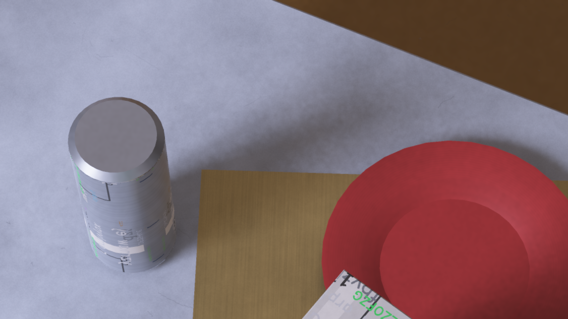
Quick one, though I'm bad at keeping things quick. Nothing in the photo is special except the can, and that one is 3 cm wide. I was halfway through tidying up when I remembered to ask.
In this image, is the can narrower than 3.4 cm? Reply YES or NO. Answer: YES
